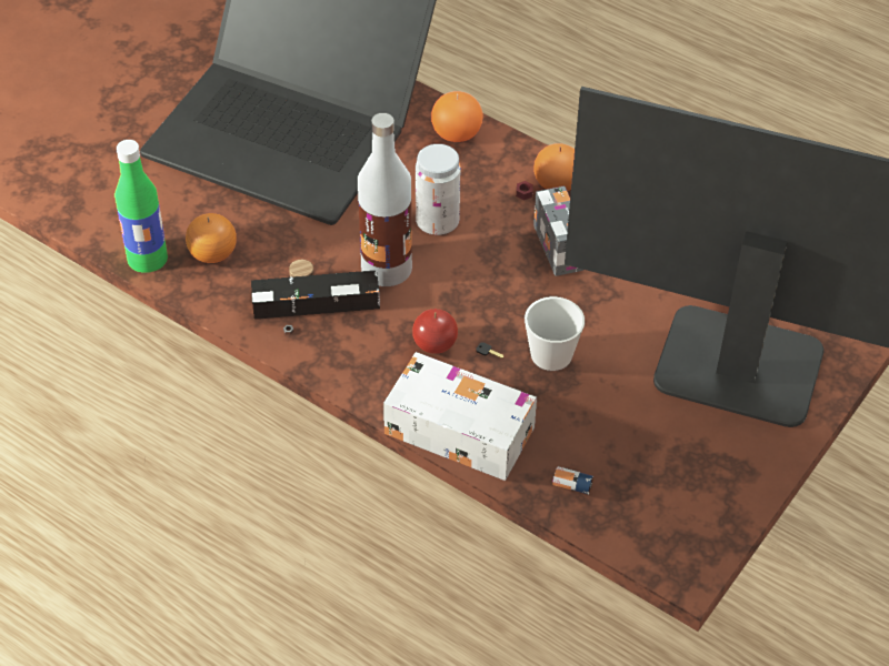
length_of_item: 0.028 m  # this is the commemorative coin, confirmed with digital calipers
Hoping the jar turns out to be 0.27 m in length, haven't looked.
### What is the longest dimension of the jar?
about 0.14 m

